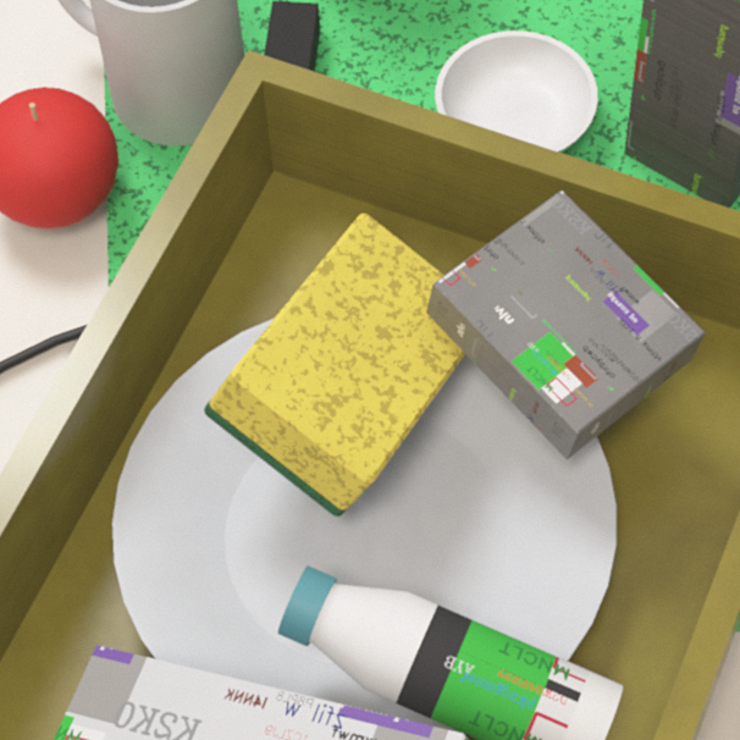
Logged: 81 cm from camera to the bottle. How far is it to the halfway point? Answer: 40.5 cm.
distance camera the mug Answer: 96.2 cm.
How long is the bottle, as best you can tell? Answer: 13.5 cm.
